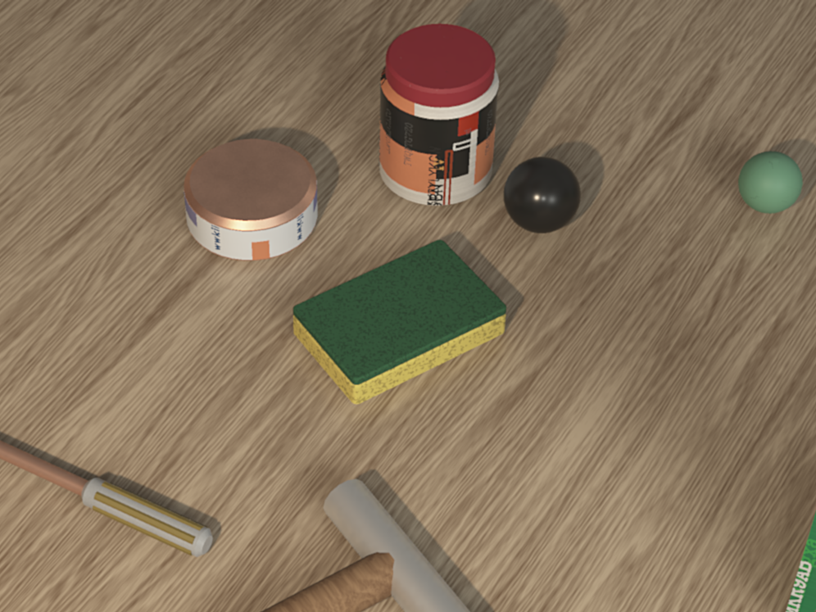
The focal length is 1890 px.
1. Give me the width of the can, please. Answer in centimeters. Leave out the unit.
8.3
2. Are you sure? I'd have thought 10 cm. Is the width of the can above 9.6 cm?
No.
